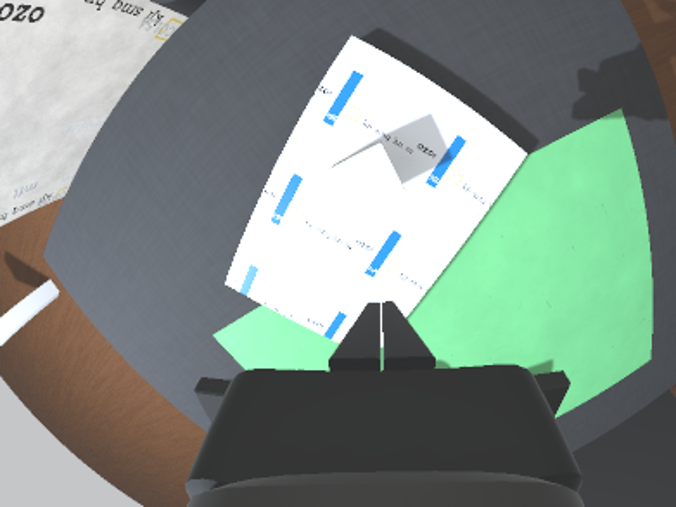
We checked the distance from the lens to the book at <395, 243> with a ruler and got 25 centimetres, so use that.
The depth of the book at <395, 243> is 25 centimetres.
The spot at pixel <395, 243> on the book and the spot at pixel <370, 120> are 9.8 centimetres apart.
